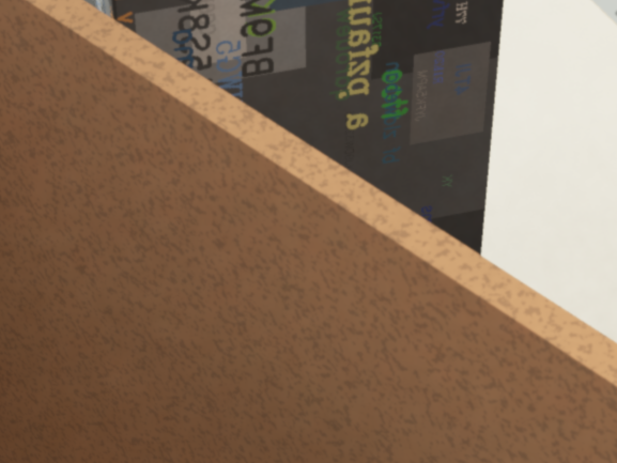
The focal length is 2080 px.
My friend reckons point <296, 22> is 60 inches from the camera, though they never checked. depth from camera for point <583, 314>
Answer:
22 inches
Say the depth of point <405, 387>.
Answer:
11.7 inches
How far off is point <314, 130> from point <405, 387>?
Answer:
4 inches
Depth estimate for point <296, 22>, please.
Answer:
14.5 inches
